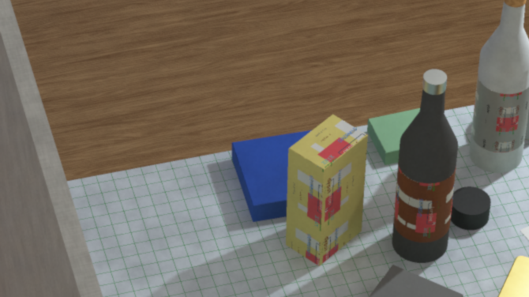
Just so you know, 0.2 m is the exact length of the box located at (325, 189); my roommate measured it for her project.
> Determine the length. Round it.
0.2 m
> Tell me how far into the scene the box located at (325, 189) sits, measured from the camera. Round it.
2.6 m
